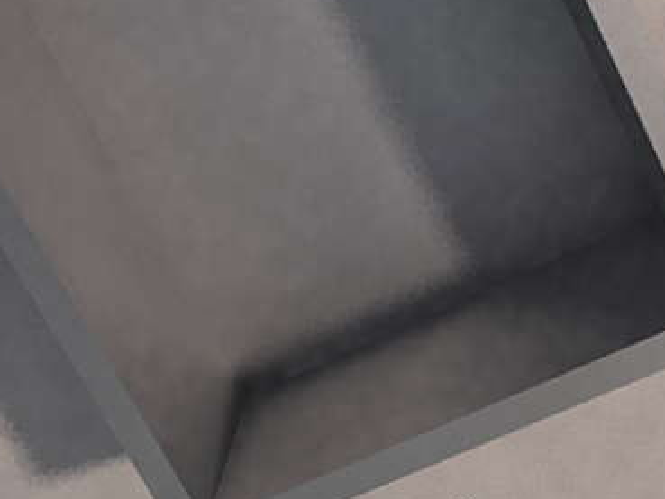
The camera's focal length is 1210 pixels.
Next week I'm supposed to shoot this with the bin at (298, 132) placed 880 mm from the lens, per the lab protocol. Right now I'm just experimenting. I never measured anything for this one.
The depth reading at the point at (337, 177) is 265 mm.
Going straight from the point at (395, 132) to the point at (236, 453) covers 76 mm.
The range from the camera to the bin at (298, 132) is 262 mm.
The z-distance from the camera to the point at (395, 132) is 261 mm.
